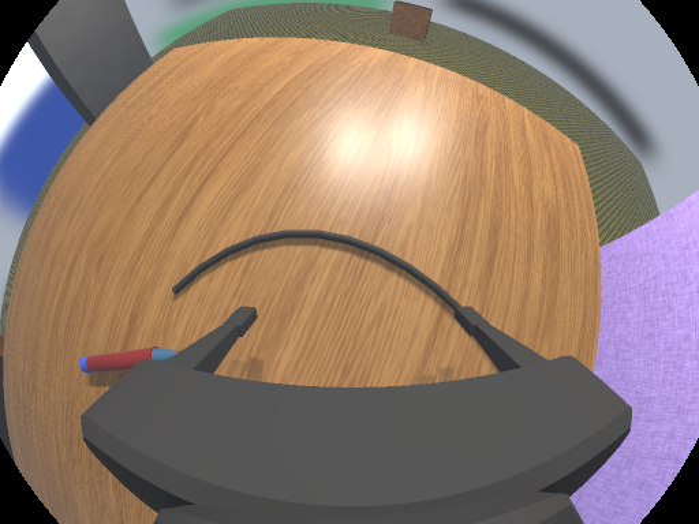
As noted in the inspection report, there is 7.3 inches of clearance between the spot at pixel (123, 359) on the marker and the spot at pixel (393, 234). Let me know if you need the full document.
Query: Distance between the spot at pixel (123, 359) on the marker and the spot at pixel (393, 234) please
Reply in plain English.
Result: Straight line: 7.3 inches.
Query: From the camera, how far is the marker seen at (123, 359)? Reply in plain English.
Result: That's 3.7 inches.
